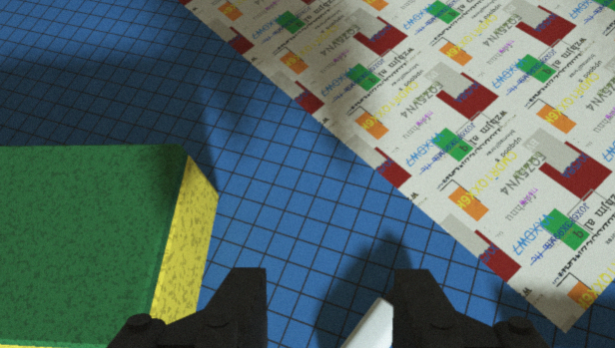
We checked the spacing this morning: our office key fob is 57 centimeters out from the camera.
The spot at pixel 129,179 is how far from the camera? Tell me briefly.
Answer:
Roughly 17.4 centimeters.
